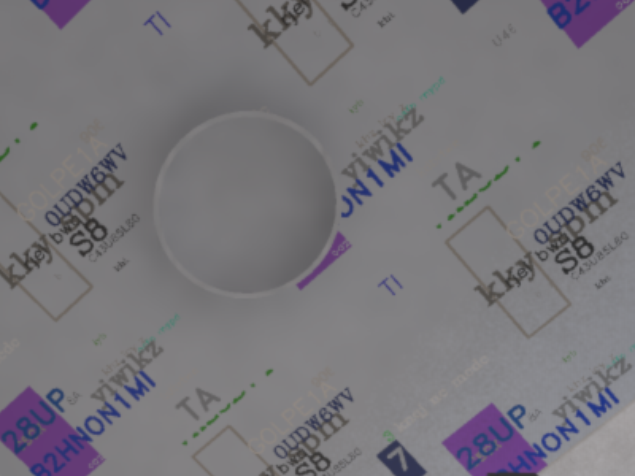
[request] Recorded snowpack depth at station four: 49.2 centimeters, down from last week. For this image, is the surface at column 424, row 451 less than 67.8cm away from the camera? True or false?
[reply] True.
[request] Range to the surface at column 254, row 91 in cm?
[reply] Approximately 42.4cm.
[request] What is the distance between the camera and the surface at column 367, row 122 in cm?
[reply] 43.8cm.
